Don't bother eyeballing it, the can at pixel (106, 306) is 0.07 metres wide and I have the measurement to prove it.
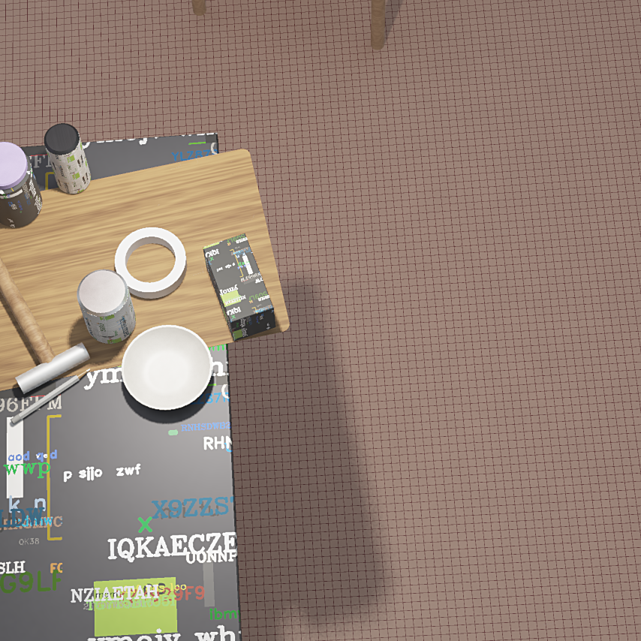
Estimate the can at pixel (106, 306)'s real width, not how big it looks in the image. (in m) 0.07 metres, as you mentioned.
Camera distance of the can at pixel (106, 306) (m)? 2.53 metres.
